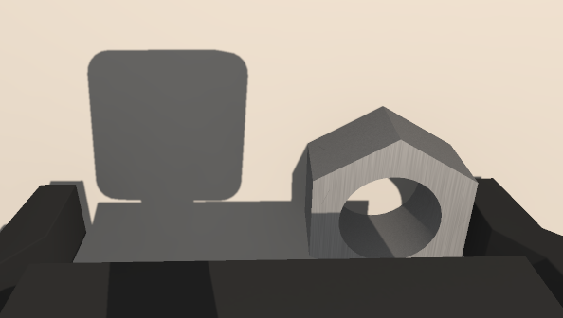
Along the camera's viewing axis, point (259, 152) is 13.6 centimeters out.
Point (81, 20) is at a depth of 11.8 centimeters.
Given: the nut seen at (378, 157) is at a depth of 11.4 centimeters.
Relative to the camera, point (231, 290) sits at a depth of 7 centimeters.
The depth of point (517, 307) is 6.9 centimeters.
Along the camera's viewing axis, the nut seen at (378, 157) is 11.4 centimeters out.
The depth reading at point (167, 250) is 15.2 centimeters.
